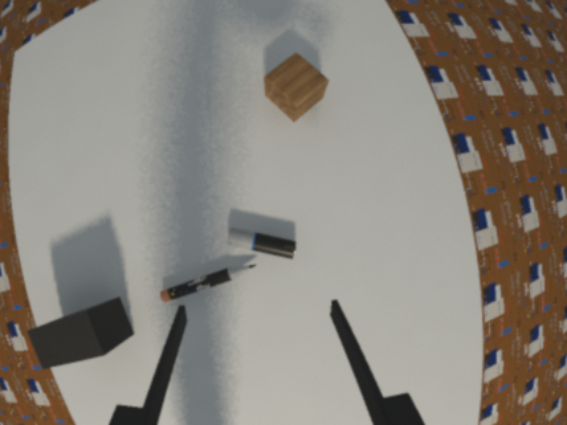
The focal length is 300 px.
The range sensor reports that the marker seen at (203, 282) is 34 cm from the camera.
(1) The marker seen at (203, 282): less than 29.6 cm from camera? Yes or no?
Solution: No
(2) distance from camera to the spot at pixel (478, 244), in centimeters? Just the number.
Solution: 115.6
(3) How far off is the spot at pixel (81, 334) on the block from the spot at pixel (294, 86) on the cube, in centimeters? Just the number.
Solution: 38
